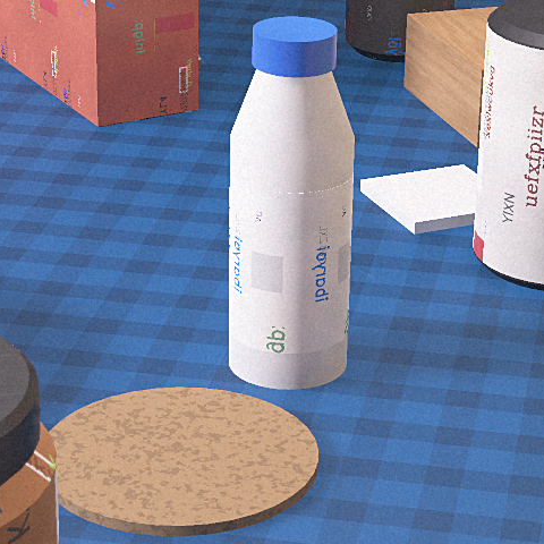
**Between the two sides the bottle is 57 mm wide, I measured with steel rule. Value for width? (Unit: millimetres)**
57 millimeters

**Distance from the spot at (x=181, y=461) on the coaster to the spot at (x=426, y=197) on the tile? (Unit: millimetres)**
336 millimeters

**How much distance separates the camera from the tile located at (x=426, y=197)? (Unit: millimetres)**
1160 millimeters

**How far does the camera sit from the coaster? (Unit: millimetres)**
872 millimeters

